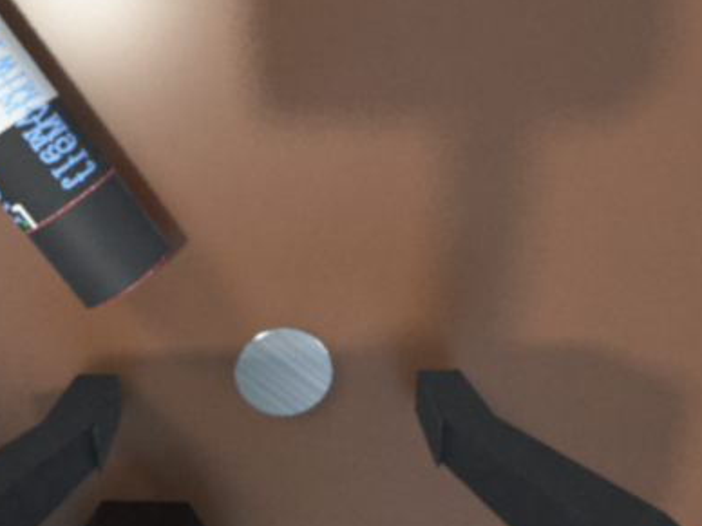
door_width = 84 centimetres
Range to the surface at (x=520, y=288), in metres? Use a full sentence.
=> The surface at (x=520, y=288) has a depth from the camera of 0.141 m.
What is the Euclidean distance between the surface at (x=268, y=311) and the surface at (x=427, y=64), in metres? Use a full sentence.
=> A string stretched from the surface at (x=268, y=311) to the surface at (x=427, y=64) would measure 0.054 m.
